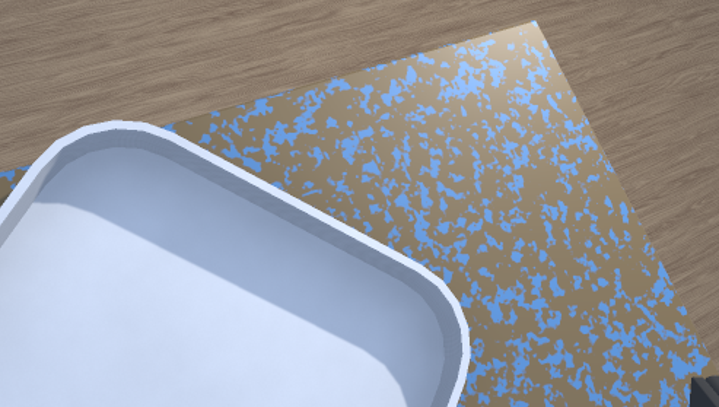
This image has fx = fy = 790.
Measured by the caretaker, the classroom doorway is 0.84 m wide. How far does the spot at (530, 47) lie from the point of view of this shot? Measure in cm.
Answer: 55.2cm.
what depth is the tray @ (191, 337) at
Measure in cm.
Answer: 42.8cm.
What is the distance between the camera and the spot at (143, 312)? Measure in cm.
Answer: 42.5cm.
